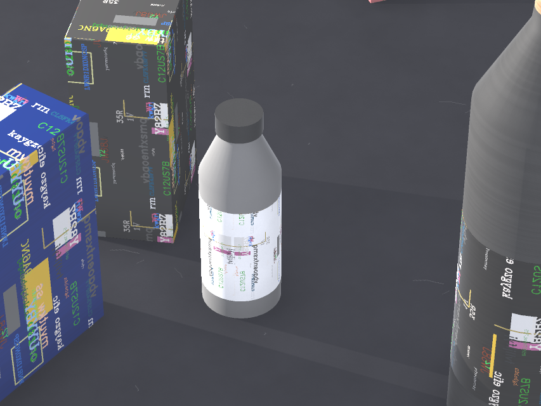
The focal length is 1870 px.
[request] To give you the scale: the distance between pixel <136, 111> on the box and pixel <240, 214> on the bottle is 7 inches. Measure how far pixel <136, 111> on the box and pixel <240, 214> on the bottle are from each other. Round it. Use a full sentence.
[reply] The vector from pixel <136, 111> on the box to pixel <240, 214> on the bottle has a length of 7 inches.
